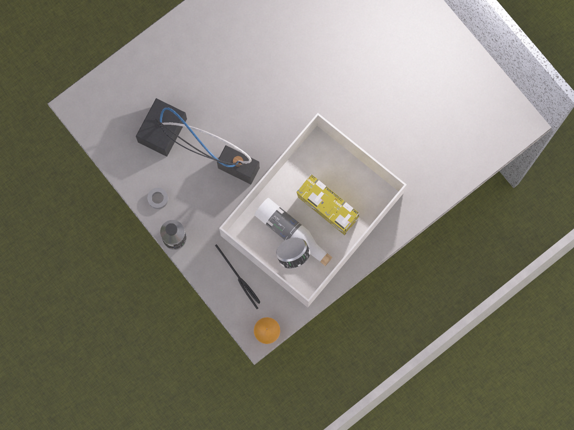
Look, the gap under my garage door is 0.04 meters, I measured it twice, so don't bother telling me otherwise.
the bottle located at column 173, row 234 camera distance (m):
4.23
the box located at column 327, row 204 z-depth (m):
4.27
